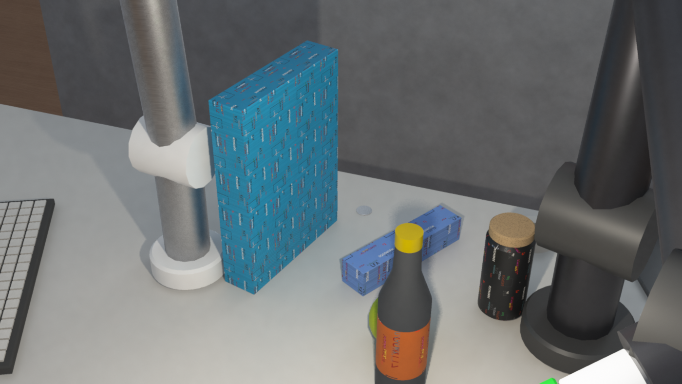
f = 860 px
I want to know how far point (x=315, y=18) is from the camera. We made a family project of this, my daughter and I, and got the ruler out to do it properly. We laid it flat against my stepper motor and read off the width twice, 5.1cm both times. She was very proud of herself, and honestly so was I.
It's 167.8cm away.
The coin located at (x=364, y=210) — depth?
132.1cm.
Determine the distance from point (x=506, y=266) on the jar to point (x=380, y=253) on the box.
My estimate is 18.7cm.
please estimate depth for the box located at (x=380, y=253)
Looks like 117.4cm.
